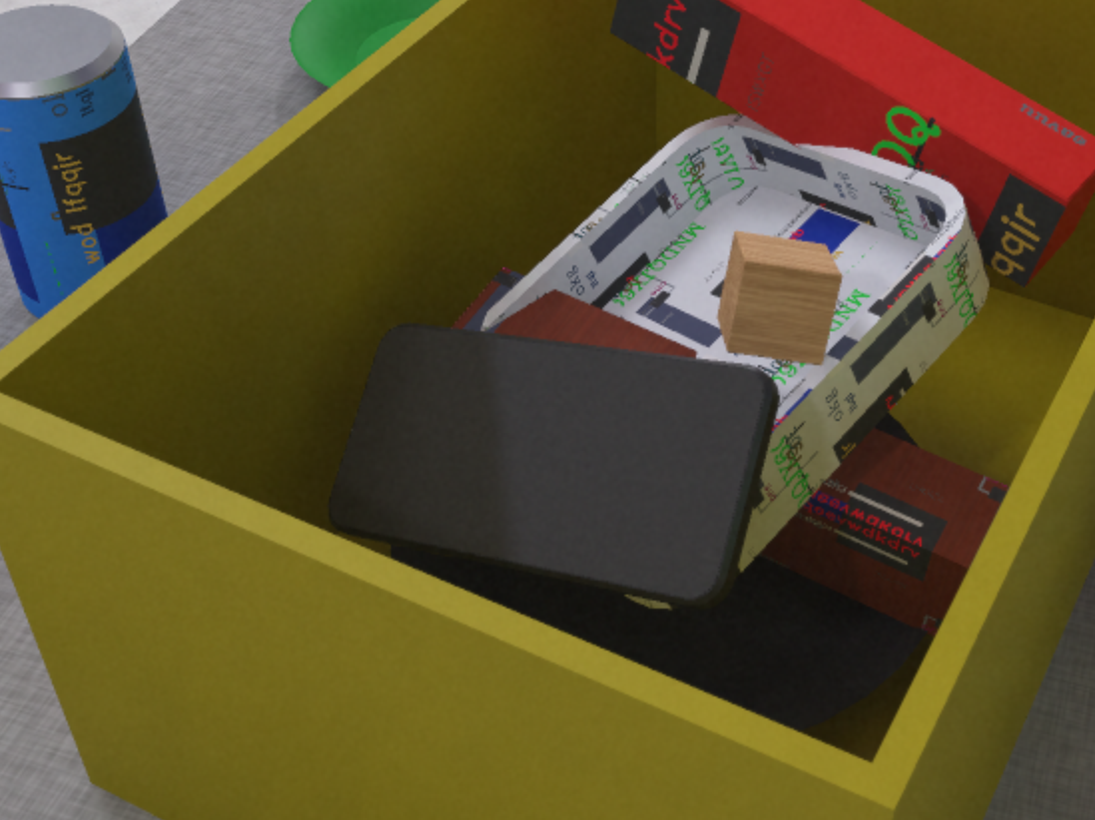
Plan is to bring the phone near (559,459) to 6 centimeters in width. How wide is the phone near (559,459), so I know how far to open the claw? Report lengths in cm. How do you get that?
Depth ≈ 48.9 cm
Endpoints: (528, 573), (577, 343)
Size in pixels = √((577 - 528)² + (573 - 343)²) = 235 px
Focal length ≈ 1650 px
Physical size = depth × size in pixels / focal length = 48.9 × 235 / 1650 = 7.0 cm
